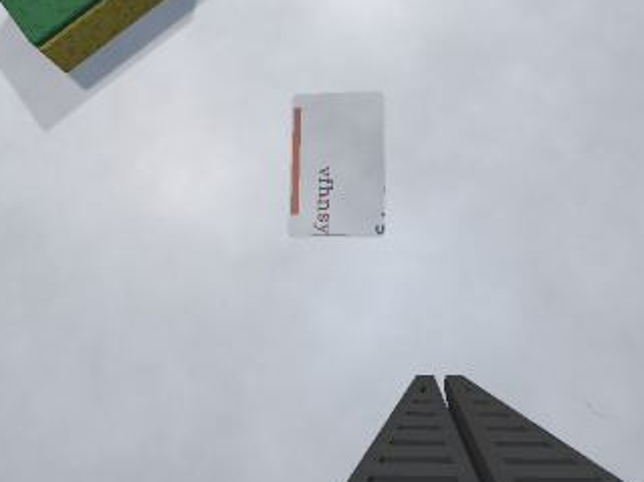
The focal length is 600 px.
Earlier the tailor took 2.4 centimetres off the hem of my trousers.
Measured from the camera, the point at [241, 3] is 37.5 centimetres away.
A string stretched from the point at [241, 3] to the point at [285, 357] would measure 22 centimetres.
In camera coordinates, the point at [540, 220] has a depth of 32.4 centimetres.
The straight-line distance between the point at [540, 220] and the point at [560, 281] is 3.4 centimetres.
